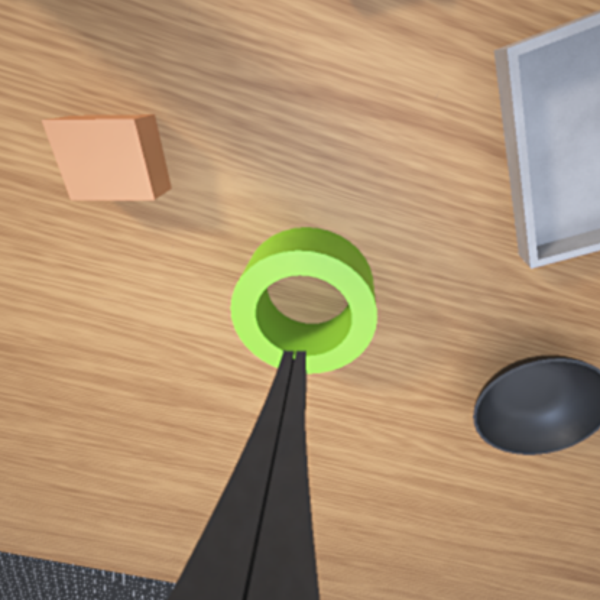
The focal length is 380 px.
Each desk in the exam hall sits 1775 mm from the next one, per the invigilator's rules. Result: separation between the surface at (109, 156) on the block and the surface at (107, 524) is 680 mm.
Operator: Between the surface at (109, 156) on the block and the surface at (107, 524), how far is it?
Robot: 680 mm
